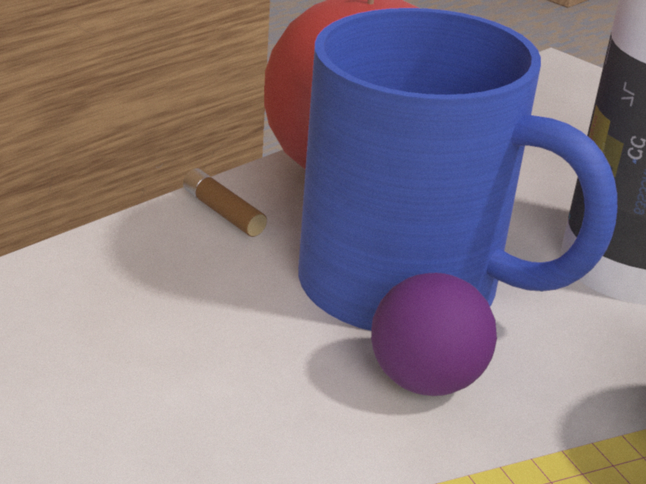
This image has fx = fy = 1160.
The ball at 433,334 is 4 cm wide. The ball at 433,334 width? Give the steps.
True size = 4.0 cm, as given
No estimate is needed, so the answer is 4.0 cm.
